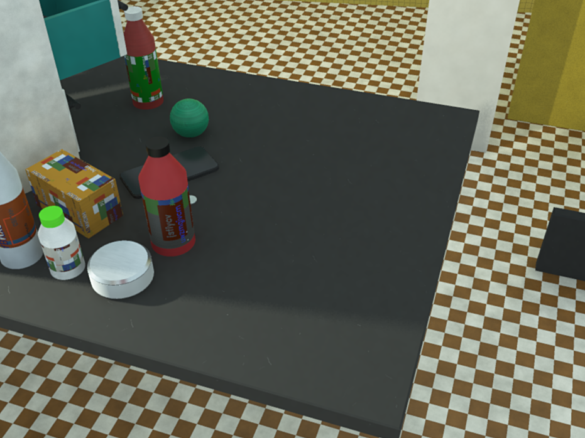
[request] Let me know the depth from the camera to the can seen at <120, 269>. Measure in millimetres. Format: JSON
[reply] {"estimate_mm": 904}
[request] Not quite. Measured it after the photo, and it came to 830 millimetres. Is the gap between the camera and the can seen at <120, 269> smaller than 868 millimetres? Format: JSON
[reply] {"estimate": true}
